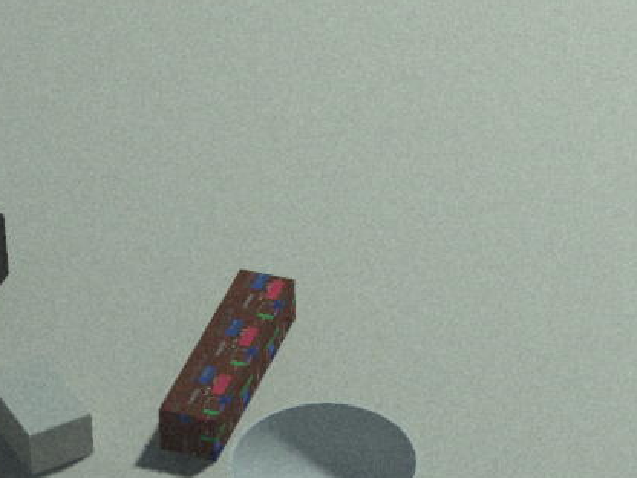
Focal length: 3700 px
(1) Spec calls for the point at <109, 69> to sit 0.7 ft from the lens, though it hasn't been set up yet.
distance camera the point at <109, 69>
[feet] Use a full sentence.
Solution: The point at <109, 69> is at a depth of 10.7 ft.
